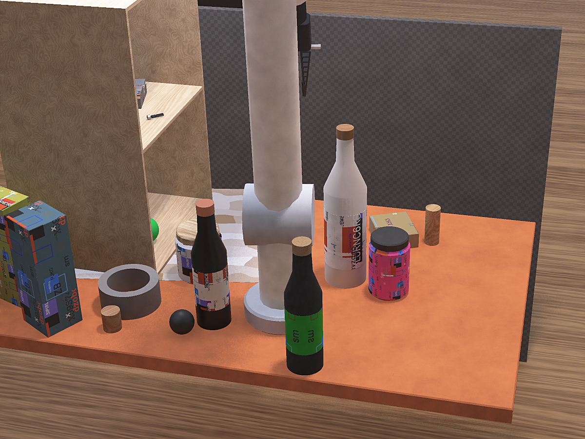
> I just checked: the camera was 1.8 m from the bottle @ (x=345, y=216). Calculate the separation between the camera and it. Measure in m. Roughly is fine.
1.8 m
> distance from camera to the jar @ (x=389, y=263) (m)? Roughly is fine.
1.8 m
